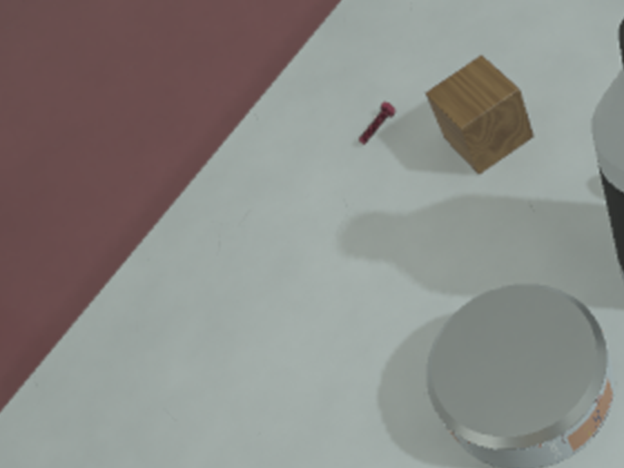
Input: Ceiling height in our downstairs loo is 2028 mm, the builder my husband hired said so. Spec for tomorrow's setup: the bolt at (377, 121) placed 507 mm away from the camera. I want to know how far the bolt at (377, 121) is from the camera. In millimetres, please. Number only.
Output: 533
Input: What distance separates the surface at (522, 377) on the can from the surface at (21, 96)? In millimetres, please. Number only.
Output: 2035
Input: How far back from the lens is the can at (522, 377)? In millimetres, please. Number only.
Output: 356
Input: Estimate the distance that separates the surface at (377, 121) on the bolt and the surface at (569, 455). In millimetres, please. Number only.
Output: 257
